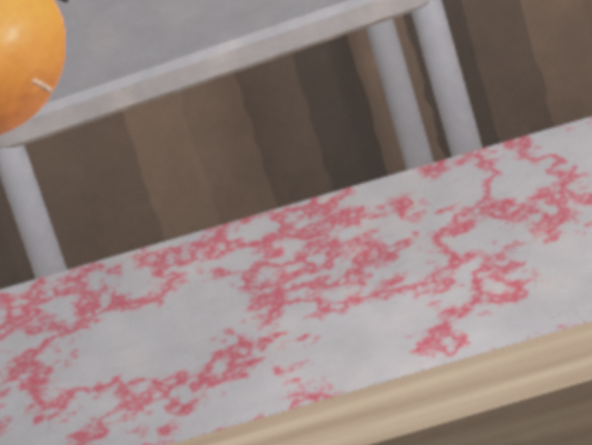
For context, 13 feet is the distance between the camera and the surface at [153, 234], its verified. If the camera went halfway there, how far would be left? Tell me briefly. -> It works out to 6.5 feet.
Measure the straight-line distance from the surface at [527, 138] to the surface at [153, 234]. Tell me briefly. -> It comes to 6.5 feet.
